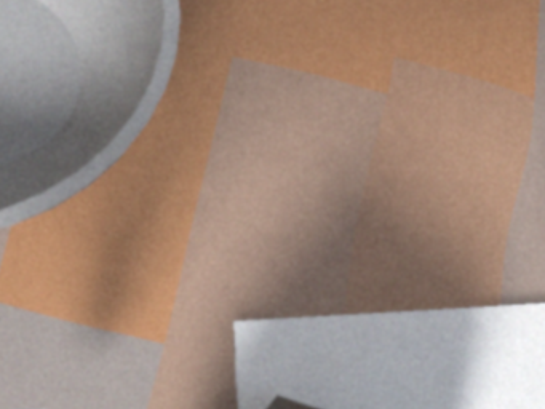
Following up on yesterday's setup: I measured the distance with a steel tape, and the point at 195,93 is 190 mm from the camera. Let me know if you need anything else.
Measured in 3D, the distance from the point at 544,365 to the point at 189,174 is 123 mm.
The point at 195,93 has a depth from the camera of 190 mm.
